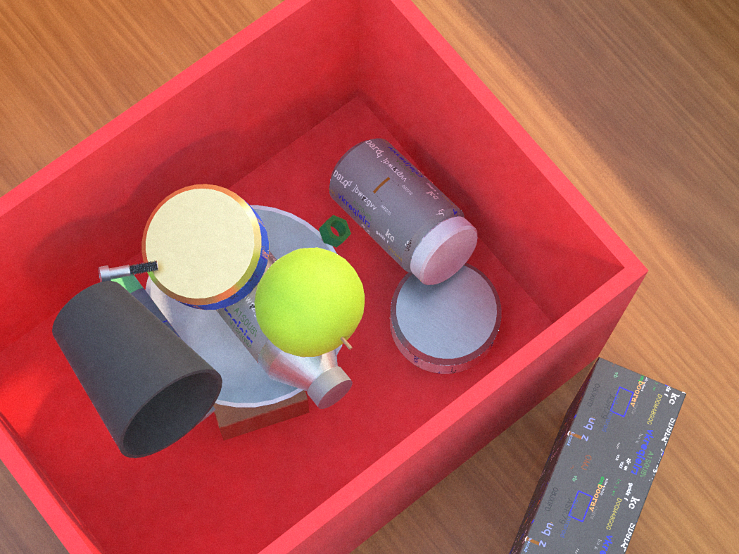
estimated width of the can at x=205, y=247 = 9 centimeters
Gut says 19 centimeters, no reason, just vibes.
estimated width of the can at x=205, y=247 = 9 centimeters
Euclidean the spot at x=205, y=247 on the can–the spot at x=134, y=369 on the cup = 12 centimeters
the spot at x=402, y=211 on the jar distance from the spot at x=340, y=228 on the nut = 5 centimeters
